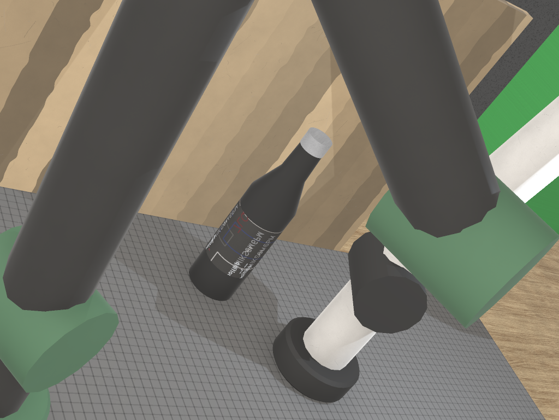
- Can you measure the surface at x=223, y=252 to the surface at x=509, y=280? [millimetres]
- 510 millimeters.
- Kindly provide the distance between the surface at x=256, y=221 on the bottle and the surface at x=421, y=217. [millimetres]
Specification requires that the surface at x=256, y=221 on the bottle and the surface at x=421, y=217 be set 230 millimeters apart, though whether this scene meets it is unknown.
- 442 millimeters.
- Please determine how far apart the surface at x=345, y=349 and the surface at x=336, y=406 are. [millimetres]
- 78 millimeters.
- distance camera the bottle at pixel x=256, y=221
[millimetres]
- 1000 millimeters.
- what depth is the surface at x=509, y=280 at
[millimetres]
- 560 millimeters.
